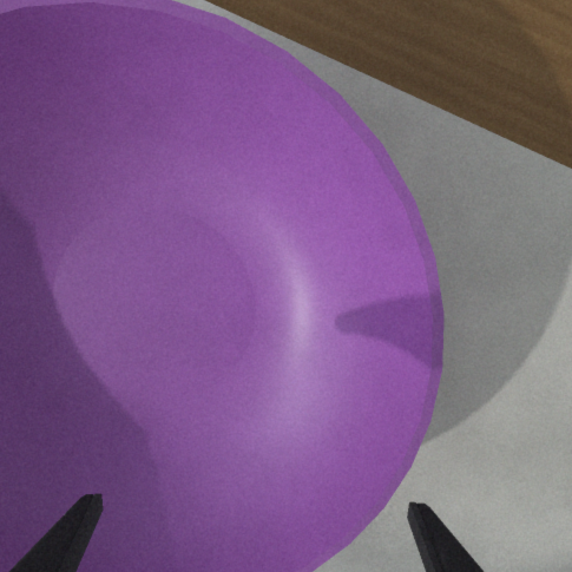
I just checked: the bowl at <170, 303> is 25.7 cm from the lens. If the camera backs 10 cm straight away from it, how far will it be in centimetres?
35.7 cm
